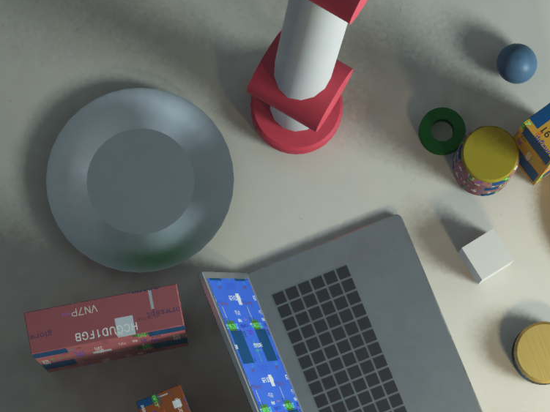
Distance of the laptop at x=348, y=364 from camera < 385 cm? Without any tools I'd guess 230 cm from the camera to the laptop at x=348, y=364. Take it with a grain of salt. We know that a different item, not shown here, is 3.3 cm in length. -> Yes.
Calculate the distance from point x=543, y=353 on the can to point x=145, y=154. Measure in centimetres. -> Estimated: 61 cm.
